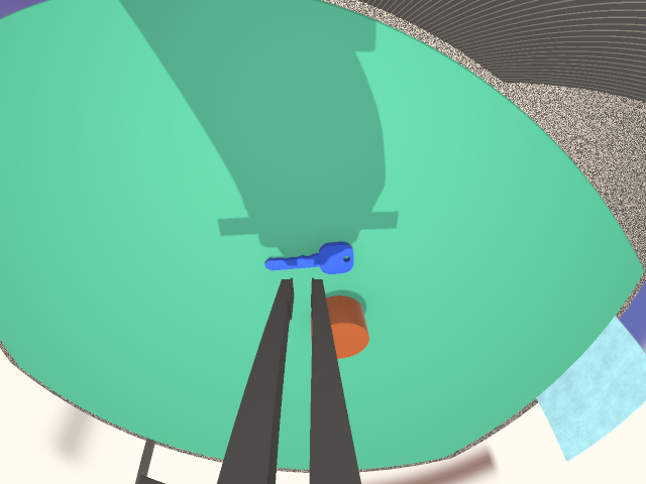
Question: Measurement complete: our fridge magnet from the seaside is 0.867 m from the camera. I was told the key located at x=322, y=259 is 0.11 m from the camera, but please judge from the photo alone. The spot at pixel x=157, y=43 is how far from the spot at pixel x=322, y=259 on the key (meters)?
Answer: ~0.147 m.

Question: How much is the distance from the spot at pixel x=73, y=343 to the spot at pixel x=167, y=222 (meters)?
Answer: ~0.255 m.

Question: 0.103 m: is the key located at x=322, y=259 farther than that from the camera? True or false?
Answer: True.

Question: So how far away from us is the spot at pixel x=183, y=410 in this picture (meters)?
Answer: ~0.261 m.

